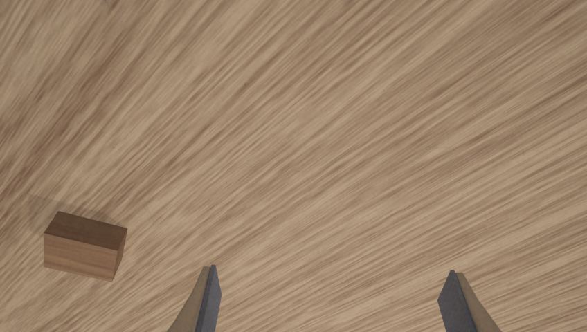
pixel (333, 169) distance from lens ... 7.4in
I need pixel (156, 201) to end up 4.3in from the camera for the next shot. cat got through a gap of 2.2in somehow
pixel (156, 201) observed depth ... 8in
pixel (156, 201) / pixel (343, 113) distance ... 4.2in
